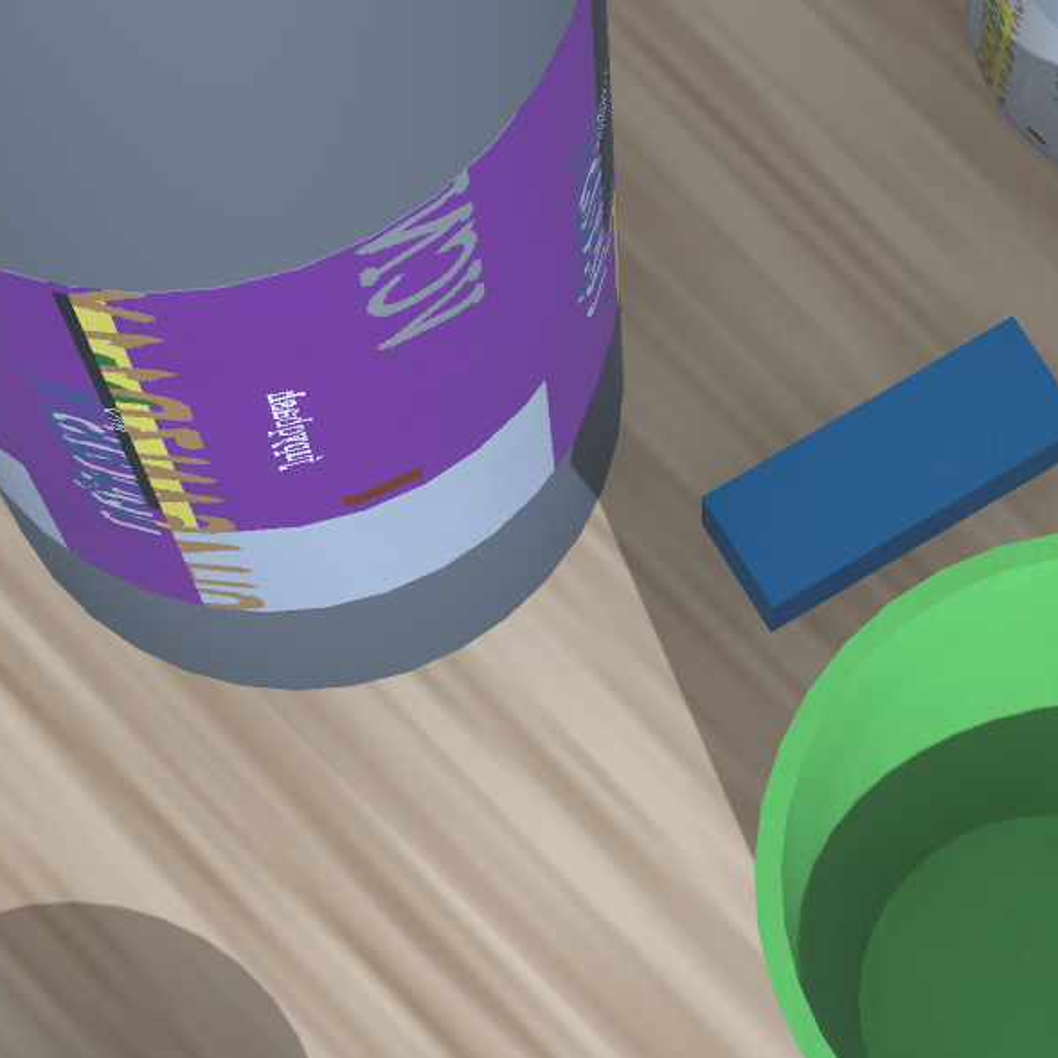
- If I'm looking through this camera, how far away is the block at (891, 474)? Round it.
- About 53 centimeters
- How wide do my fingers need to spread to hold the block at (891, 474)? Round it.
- About 2 centimeters
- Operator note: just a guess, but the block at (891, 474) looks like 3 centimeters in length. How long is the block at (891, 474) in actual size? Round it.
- About 5 centimeters
